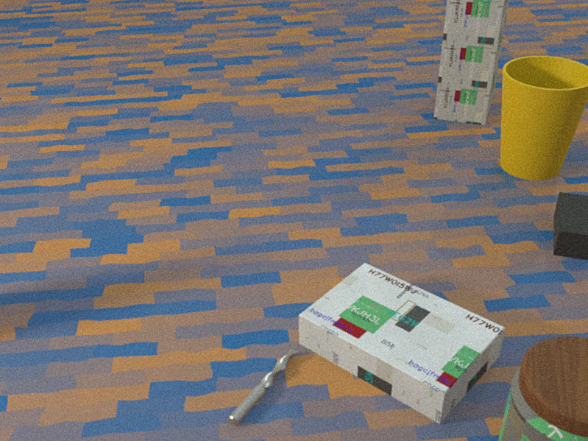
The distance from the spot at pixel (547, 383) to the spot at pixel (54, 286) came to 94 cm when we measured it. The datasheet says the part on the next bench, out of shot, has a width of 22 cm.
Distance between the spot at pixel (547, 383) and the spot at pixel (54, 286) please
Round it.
94 cm.
